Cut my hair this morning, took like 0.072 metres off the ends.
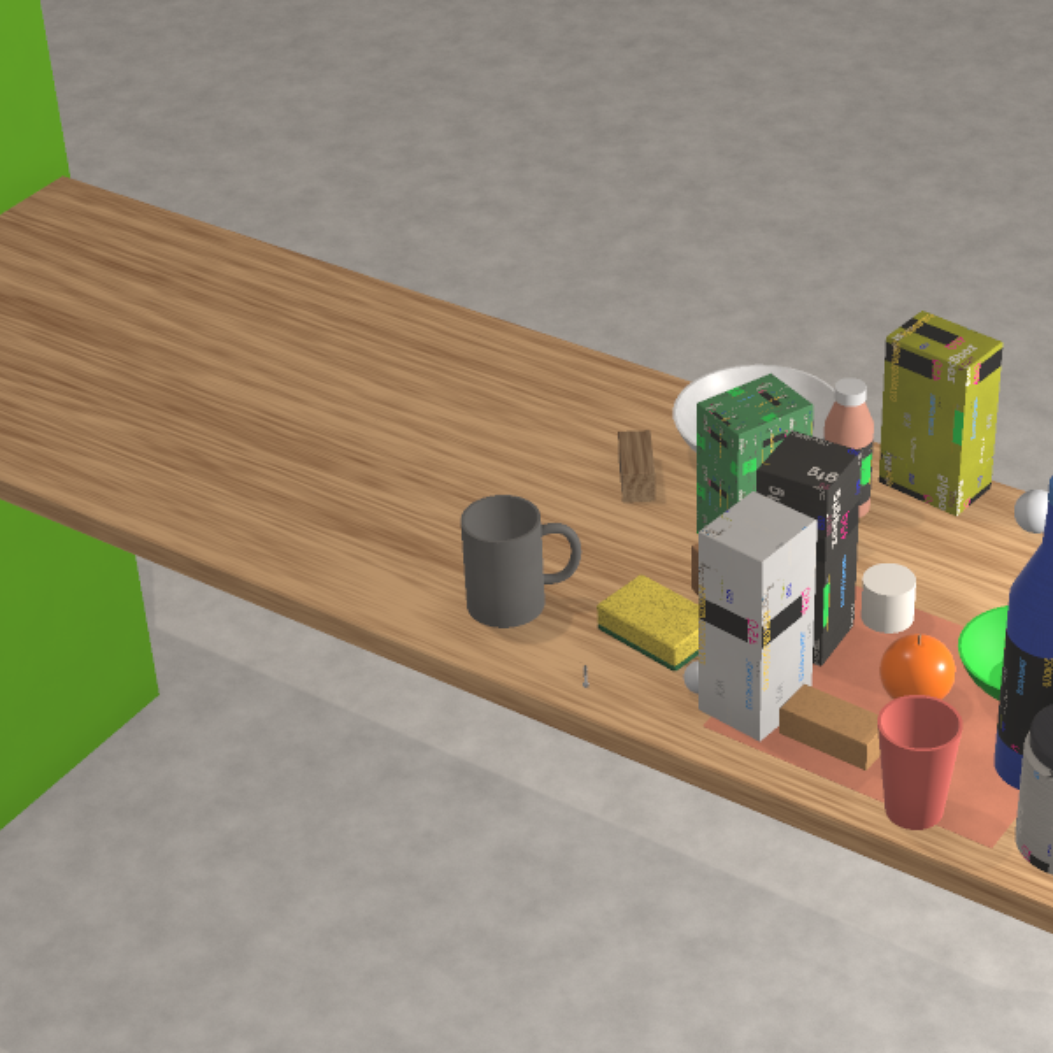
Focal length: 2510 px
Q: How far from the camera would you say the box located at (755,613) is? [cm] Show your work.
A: True size: about 21.8 cm
Edges: (751, 736), (759, 493)
Size in the image = sqrt((759 - 751)^2 + (736 - 493)^2) = 243 px
Distance = focal length * true size / size in the image = 2510 * 21.8 / 243 = 225.2 cm
